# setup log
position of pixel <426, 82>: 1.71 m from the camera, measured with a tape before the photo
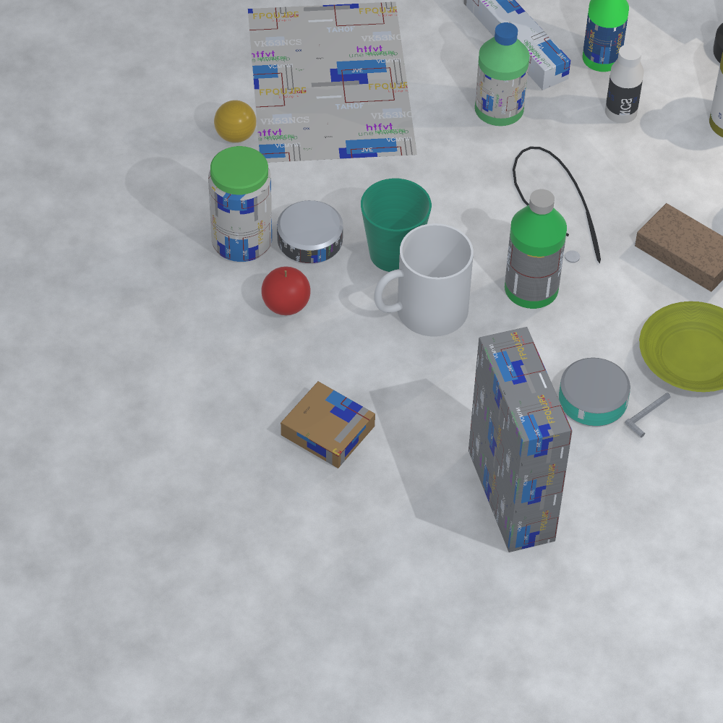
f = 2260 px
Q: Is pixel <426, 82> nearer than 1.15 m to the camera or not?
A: no
